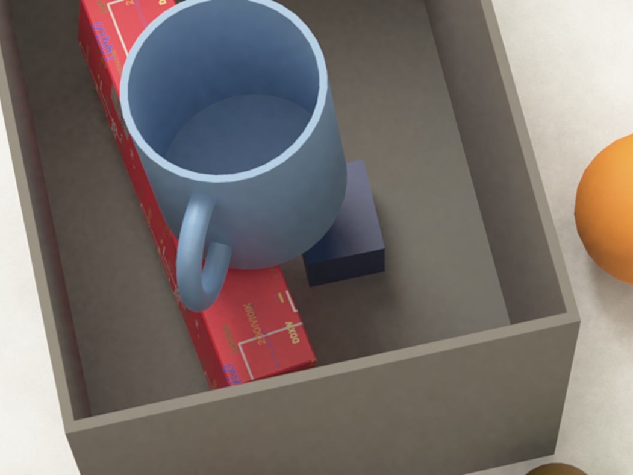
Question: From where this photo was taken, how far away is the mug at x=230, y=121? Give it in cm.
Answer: 112.6 cm

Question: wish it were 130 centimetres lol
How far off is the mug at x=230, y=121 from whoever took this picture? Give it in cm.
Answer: 112.6 cm

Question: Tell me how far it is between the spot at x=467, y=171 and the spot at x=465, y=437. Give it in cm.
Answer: 15.3 cm

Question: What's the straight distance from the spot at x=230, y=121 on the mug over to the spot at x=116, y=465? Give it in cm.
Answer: 17.8 cm

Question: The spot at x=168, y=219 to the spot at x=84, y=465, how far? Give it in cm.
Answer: 12.7 cm

